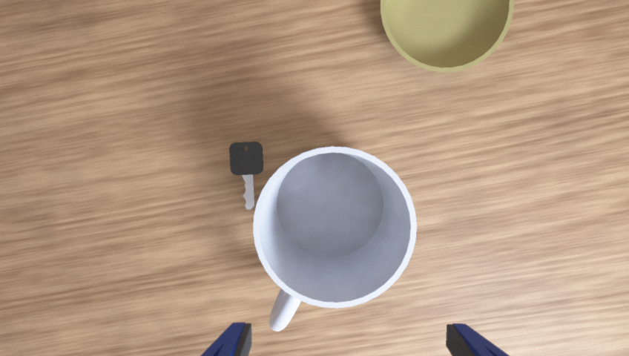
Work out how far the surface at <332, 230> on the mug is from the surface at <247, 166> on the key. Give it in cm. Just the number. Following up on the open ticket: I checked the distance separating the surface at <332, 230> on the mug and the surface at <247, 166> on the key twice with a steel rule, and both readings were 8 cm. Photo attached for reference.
8
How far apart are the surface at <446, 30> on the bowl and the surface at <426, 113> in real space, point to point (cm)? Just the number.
6
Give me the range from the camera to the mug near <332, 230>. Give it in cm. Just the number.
28.2
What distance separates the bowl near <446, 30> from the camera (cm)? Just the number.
27
